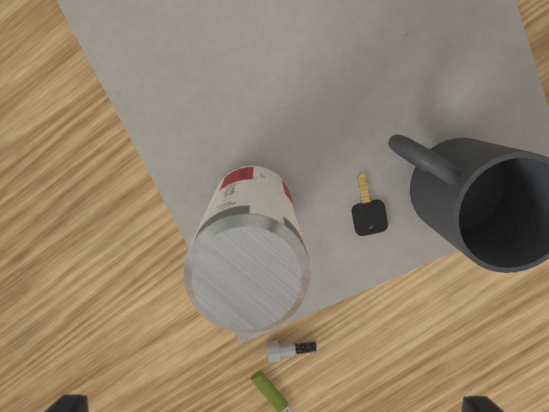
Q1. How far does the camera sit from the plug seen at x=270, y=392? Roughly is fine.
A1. Around 0.35 m.

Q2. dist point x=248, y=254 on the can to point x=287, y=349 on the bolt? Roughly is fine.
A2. Around 0.17 m.

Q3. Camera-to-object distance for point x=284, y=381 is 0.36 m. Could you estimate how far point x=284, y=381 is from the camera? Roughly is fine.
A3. 0.36 m.

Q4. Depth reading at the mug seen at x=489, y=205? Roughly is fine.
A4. Around 0.33 m.

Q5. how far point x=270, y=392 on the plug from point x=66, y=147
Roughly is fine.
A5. Around 0.23 m.

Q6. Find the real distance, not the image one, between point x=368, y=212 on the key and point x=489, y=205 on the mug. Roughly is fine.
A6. Around 0.08 m.

